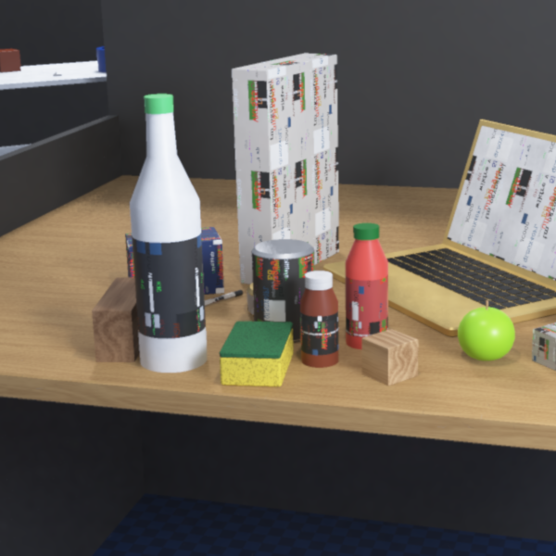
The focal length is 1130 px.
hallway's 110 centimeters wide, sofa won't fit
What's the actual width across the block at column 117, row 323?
approx. 5 centimeters
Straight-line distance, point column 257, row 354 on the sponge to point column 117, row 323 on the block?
approx. 18 centimeters
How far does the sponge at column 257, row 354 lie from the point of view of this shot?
approx. 119.6 centimeters
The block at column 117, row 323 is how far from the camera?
approx. 127.1 centimeters
